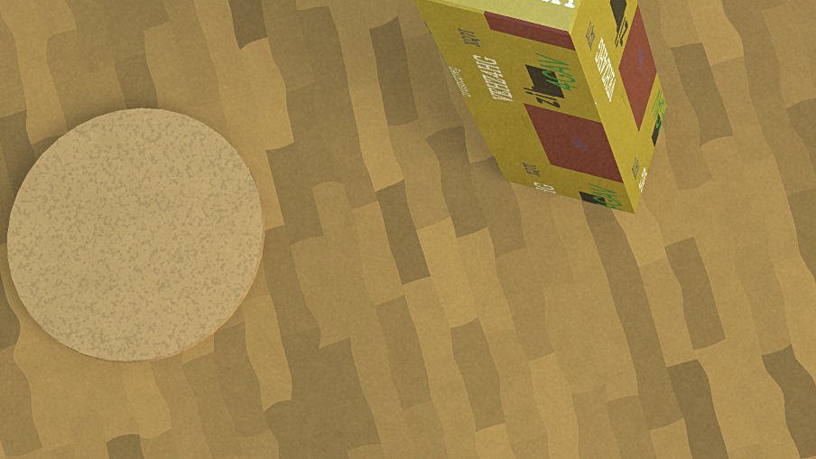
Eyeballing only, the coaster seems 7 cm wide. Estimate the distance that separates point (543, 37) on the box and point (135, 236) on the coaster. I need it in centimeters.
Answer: 24.1 cm
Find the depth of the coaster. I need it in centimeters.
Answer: 97.3 cm
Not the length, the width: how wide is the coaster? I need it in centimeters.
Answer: 8.7 cm
